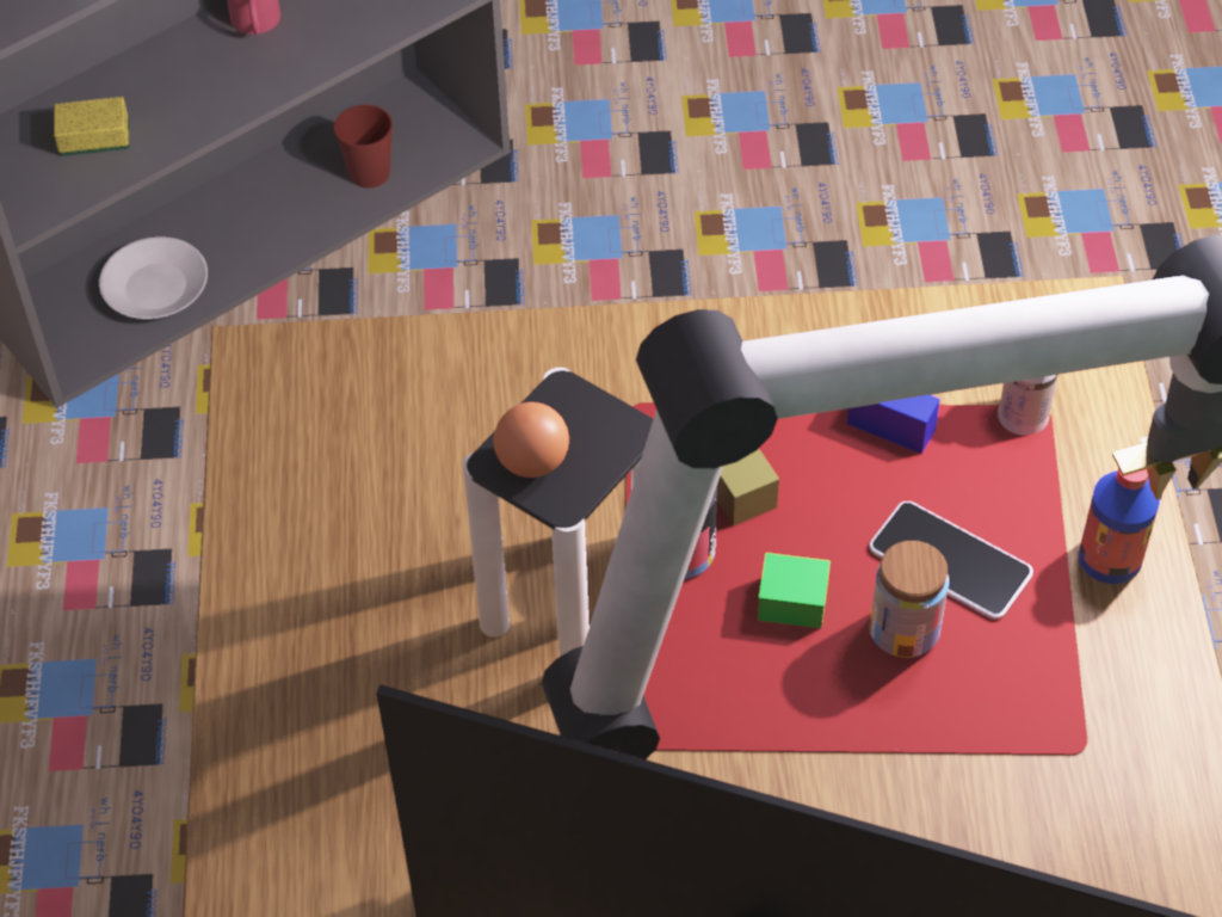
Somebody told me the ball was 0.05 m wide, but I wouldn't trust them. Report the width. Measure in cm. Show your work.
Depth: about 213.8 cm
Opposite edges: (494, 439), (567, 439)
Size in pixels = 567 - 494 = 73 px
Focal length: about 2430 px
Physical size = depth * size in pixels / focal length = 213.8 * 73 / 2430 = 6.4 cm
